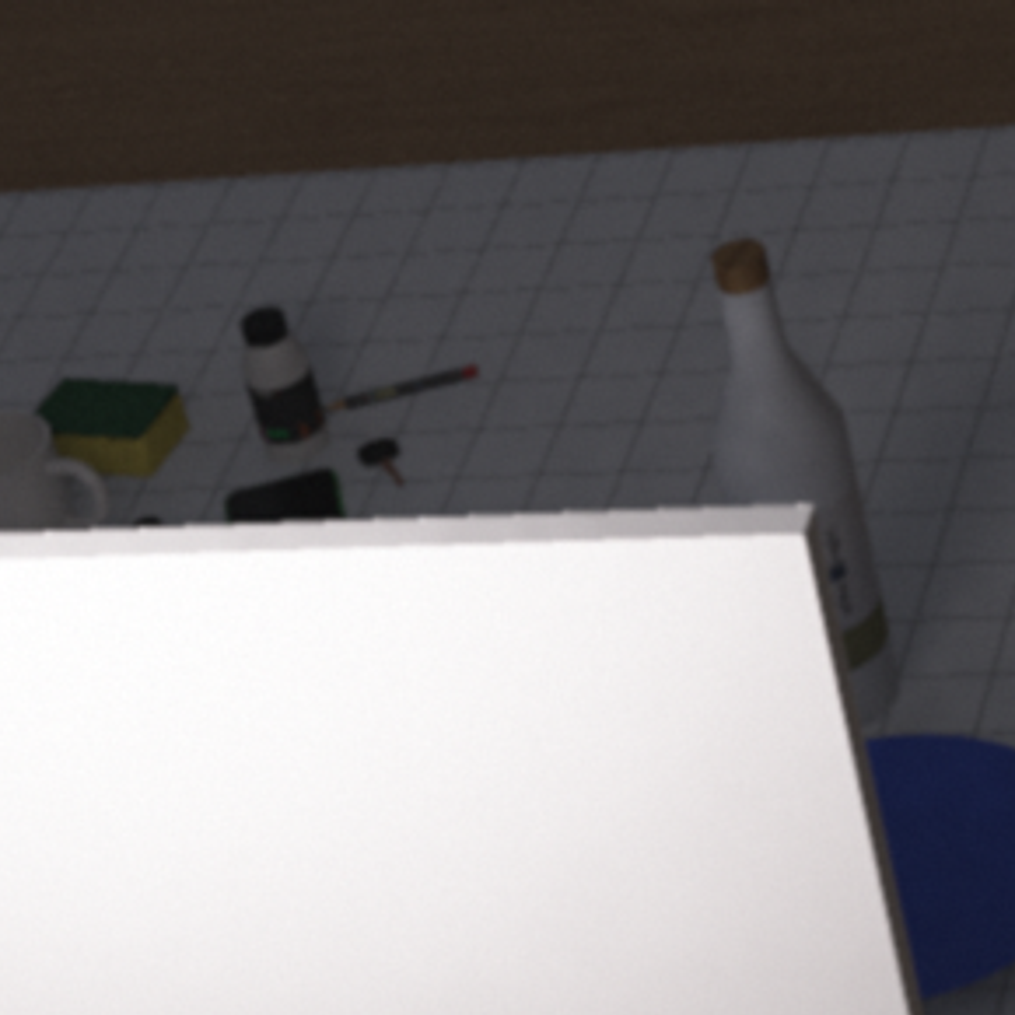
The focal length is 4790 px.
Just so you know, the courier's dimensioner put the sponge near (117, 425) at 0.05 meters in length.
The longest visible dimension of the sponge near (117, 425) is 0.05 meters.
